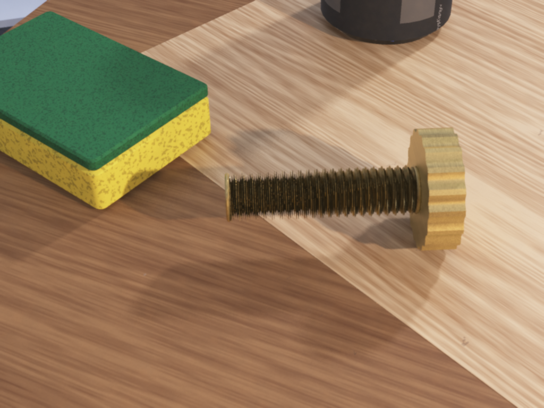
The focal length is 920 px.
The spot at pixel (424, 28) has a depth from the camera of 47.7 cm.
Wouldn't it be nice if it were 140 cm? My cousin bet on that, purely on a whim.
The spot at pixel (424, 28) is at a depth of 47.7 cm.
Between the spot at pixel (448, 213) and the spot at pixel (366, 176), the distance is 3.6 cm.
